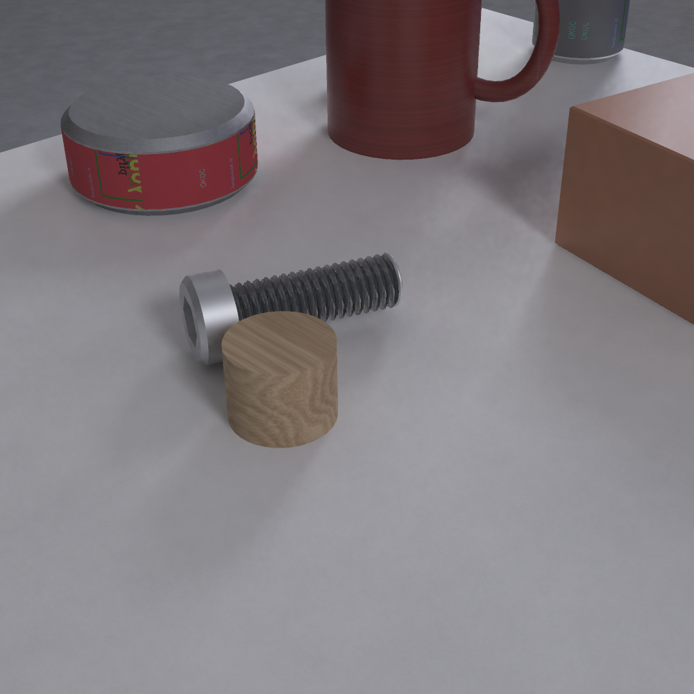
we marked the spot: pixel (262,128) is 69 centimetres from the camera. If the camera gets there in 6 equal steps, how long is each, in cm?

11.5 centimetres

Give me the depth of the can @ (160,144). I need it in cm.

56.3 centimetres

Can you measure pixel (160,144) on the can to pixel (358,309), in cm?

16 centimetres

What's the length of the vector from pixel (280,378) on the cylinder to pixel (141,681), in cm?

12.2 centimetres

